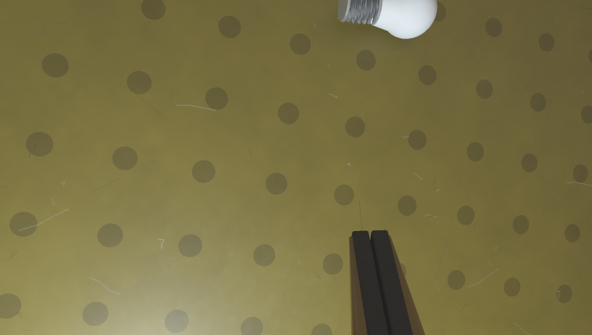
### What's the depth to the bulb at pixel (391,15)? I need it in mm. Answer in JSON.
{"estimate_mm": 274}

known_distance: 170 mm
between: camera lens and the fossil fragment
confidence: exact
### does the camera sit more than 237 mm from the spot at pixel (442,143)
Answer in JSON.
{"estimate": true}

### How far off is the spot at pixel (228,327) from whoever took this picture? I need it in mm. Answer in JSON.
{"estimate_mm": 280}

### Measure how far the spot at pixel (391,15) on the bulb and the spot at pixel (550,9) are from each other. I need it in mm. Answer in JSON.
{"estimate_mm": 177}

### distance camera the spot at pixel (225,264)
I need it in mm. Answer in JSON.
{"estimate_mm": 280}

